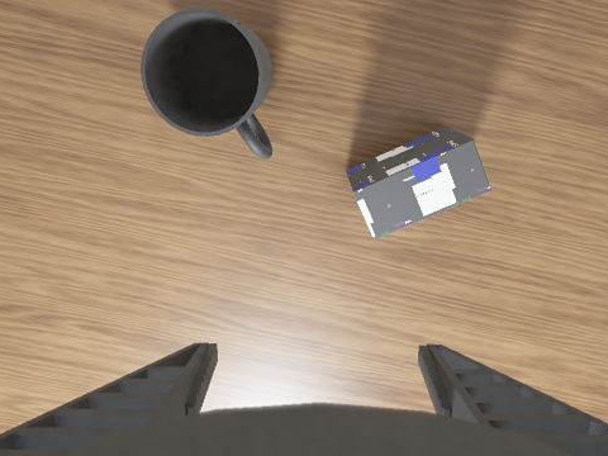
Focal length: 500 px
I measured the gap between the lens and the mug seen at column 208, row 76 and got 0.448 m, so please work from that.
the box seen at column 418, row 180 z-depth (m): 0.398
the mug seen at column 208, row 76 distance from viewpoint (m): 0.448
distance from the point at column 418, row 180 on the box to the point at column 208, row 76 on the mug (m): 0.207
